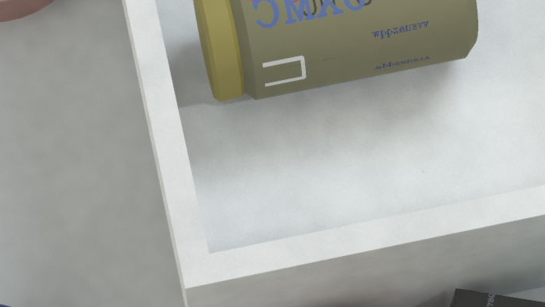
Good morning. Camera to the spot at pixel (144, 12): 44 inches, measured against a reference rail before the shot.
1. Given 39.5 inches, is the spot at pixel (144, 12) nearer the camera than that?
No.
